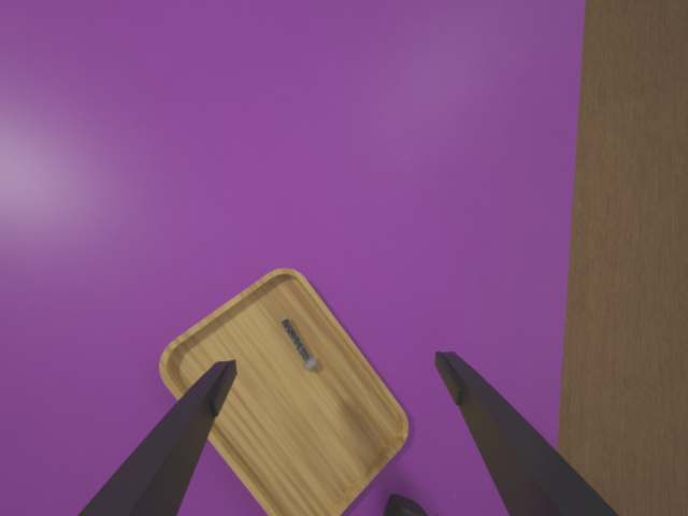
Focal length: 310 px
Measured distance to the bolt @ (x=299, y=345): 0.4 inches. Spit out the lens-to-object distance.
About 8.5 inches, going by the photo. Is 0.4 inches a typo?
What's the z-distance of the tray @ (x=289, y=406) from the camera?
8.5 inches
